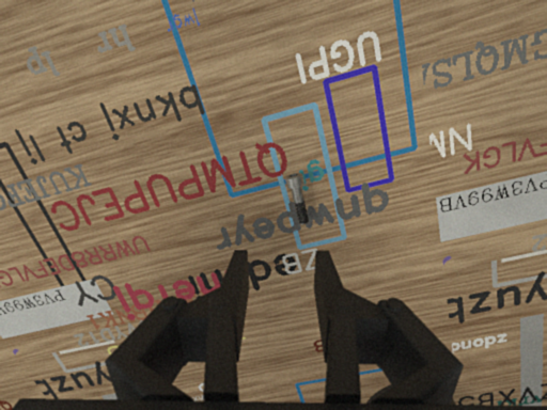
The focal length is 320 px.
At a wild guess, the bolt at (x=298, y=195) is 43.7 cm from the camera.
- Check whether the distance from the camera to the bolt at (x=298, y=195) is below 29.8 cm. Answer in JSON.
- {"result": true}
